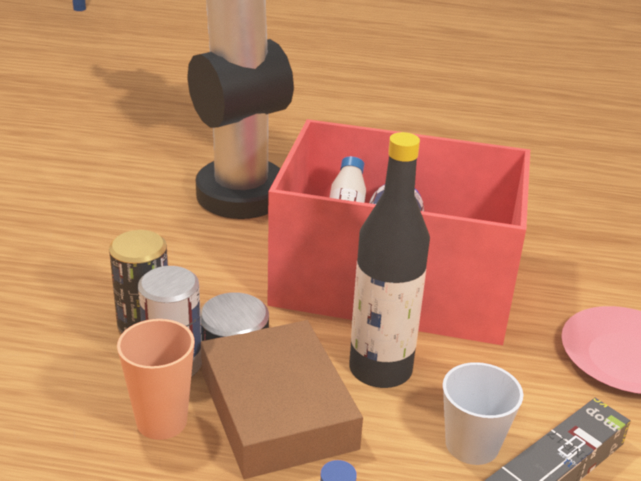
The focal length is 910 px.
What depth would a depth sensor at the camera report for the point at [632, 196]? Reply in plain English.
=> Looks like 1.432 m.
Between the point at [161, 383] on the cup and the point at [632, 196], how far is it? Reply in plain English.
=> About 0.866 m, straight-line.
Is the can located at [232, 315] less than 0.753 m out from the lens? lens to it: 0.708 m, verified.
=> Yep
